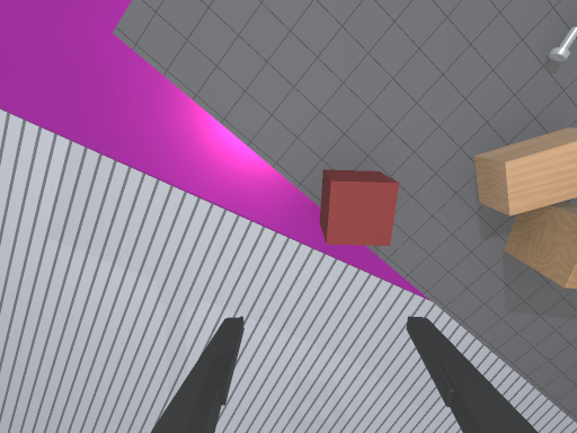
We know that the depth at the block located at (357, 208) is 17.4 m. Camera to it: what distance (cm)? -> I think there's been a mix-up: it looks like 17.4 centimetres, not 17.4 m.
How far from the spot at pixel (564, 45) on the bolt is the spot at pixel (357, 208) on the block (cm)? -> 15.4 centimetres
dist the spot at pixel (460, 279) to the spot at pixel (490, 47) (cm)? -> They're about 15.8 centimetres apart.
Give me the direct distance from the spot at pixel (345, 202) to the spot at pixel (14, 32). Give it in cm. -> Roughly 21.9 centimetres in a straight line.
